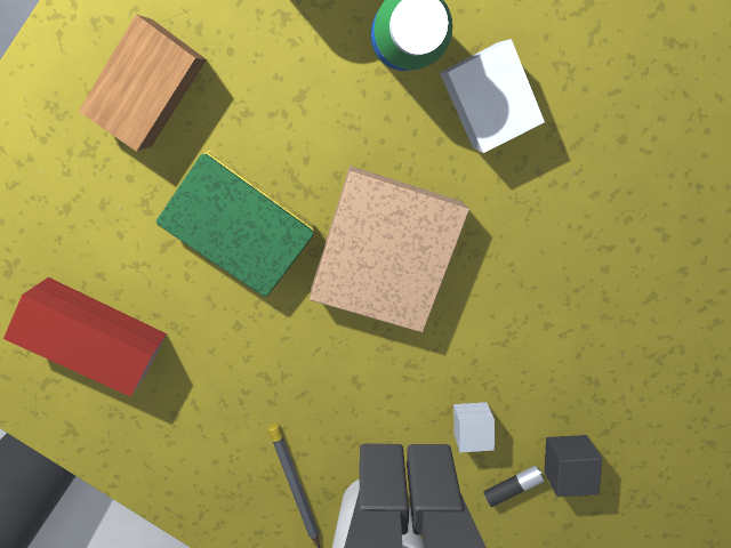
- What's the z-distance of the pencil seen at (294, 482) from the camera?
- About 500 mm.
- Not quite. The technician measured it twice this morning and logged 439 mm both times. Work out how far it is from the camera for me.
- 439 mm.
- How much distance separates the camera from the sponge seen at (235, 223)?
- About 365 mm.
